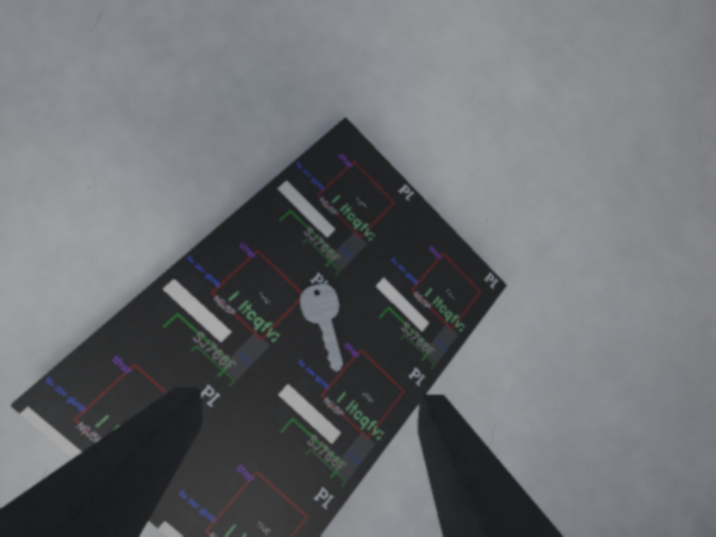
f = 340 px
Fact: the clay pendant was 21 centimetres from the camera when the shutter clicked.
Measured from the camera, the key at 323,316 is 20 centimetres away.
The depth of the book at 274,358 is 19 centimetres.
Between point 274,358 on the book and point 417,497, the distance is 14 centimetres.
